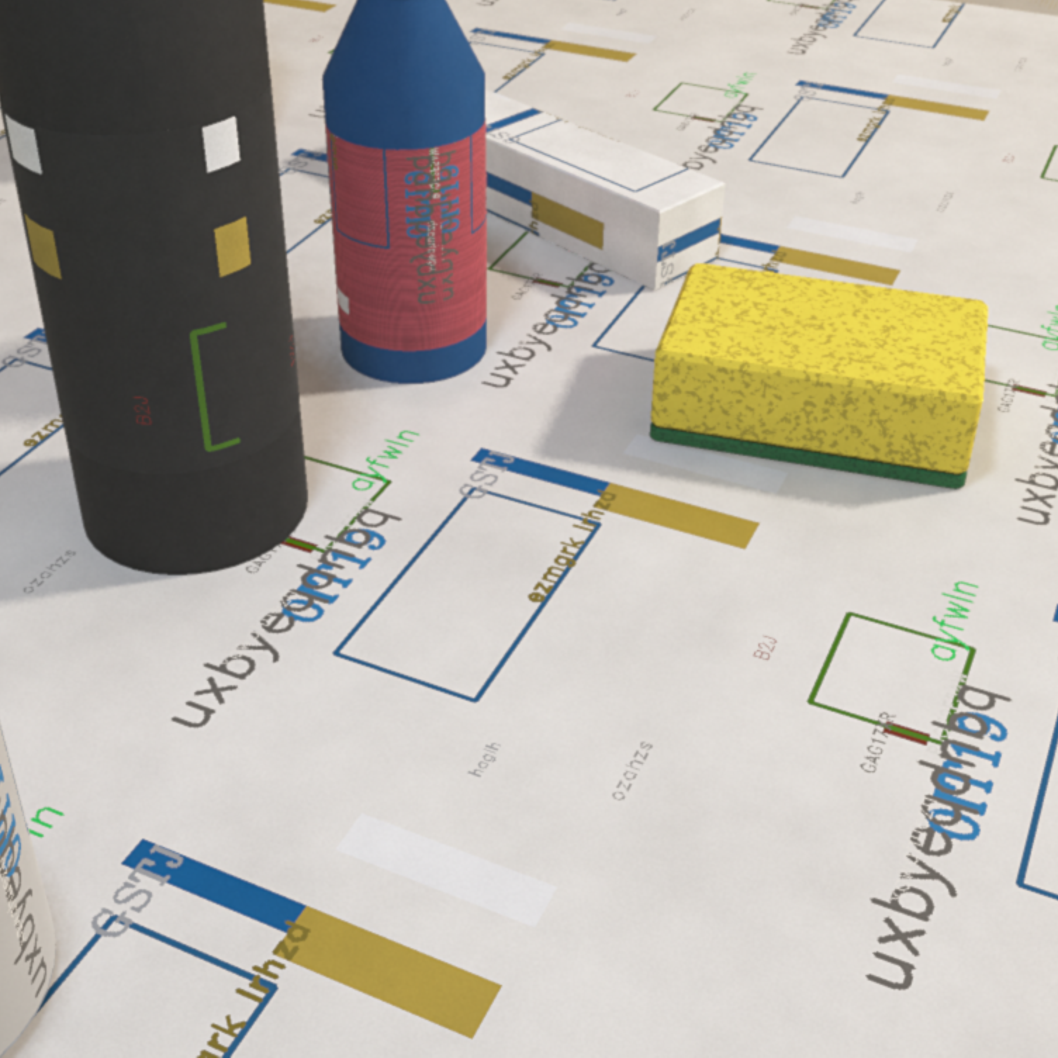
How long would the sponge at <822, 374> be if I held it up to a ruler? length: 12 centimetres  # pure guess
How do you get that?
Distance ≈ 51.8 cm
Edges: (657, 345), (982, 397)
Span in the image = sqrt((982 - 657)^2 + (397 - 345)^2) = 329 px
Focal length ≈ 1520 px
Physical span = distance * span in the image / focal length = 51.8 * 329 / 1520 = 11.2 cm
